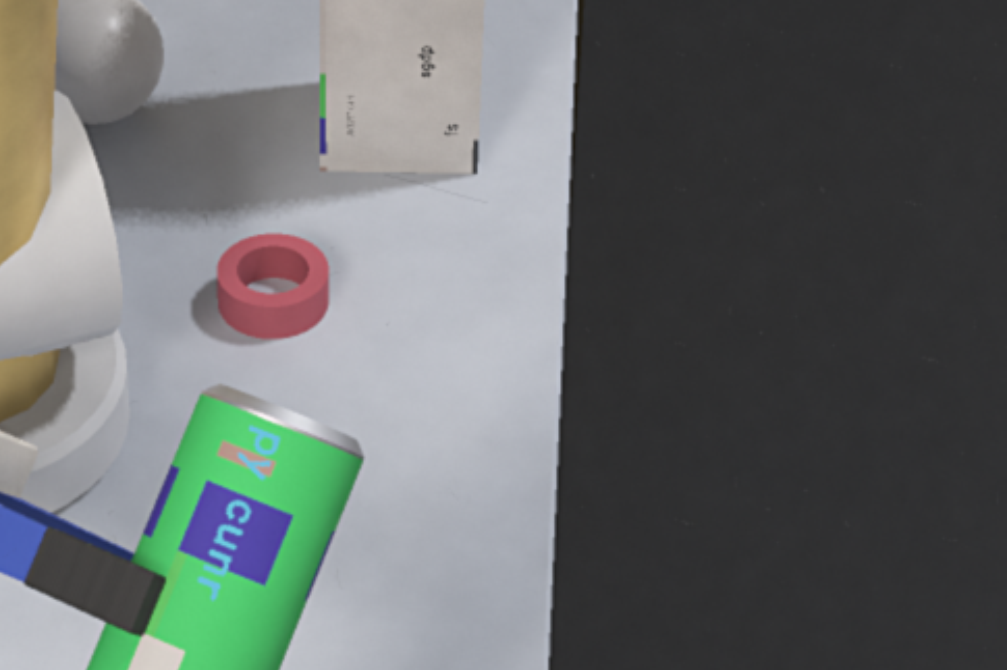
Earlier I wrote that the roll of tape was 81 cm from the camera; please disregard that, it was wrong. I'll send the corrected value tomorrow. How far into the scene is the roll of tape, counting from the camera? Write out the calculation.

Physical span ≈ 4.7 cm
Endpoints: (219, 286), (327, 286)
Span in pixels = 327 - 219 = 108 px
Focal length ≈ 2800 px
Depth = focal length * physical span / span in pixels = 2800 * 4.7 / 108 = 121.9 cm
